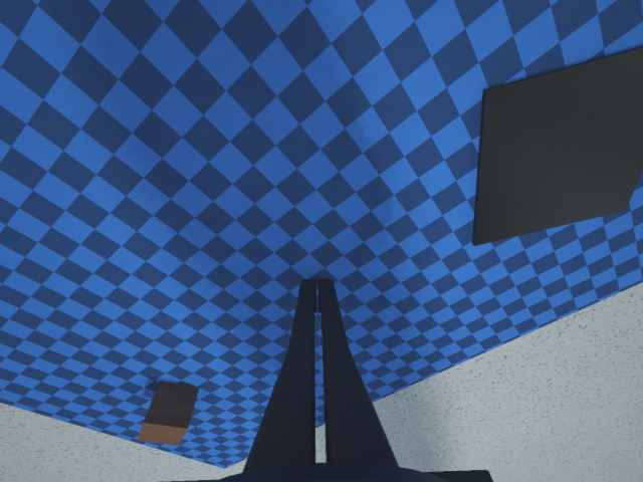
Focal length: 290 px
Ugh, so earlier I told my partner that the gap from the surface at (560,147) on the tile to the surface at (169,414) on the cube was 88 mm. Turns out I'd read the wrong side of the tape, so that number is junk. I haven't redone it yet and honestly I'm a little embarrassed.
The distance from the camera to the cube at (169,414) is 184 mm.
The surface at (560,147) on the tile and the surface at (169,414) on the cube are 253 mm apart.
